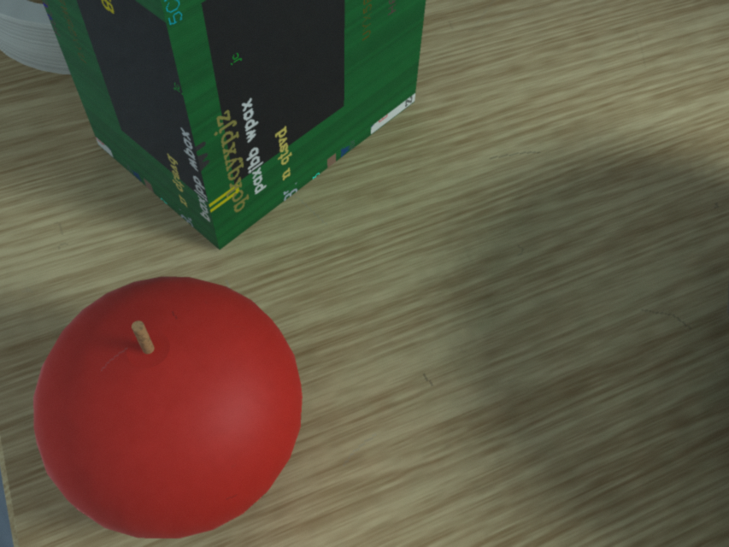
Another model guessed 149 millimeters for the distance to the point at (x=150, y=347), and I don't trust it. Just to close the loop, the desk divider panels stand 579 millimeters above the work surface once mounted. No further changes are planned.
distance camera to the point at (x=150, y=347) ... 159 millimeters
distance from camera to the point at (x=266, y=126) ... 225 millimeters
